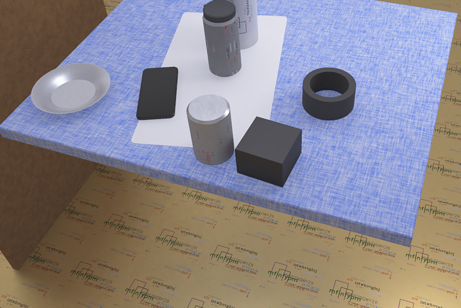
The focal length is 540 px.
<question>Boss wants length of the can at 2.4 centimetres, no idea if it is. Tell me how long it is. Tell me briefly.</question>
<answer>Looks like 12.5 centimetres.</answer>
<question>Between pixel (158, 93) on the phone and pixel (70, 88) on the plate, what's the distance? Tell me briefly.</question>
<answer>Somewhere around 19 centimetres.</answer>
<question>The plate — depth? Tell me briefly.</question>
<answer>Somewhere near 112.5 centimetres.</answer>
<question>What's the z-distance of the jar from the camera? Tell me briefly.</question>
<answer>Depth: 106.3 centimetres.</answer>
